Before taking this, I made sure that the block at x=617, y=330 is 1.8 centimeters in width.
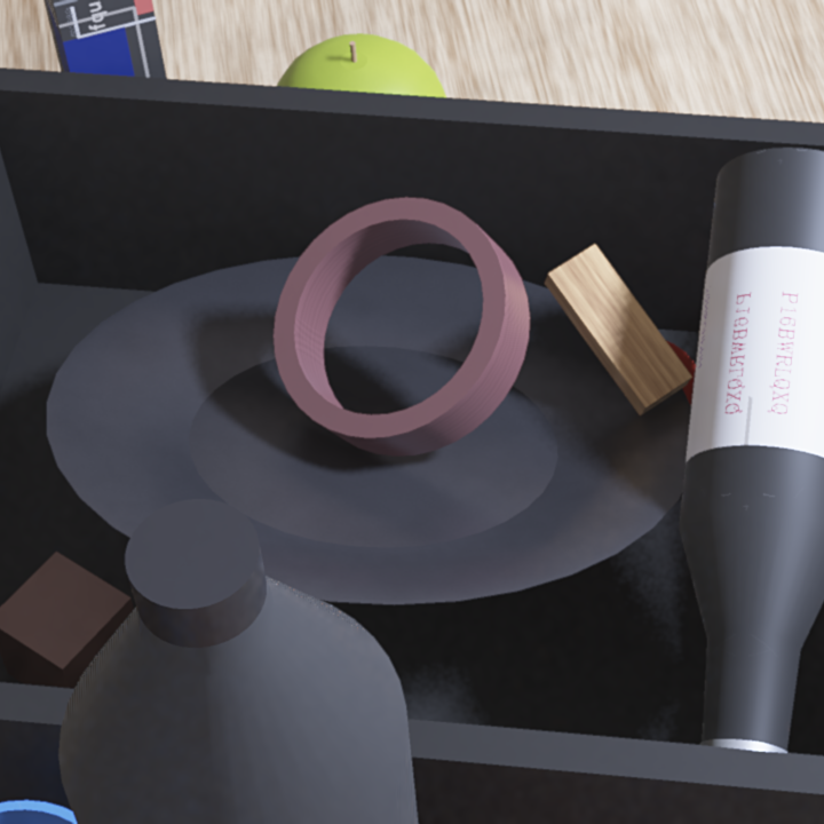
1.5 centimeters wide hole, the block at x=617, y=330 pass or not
no
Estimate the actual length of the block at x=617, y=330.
4.8 centimeters
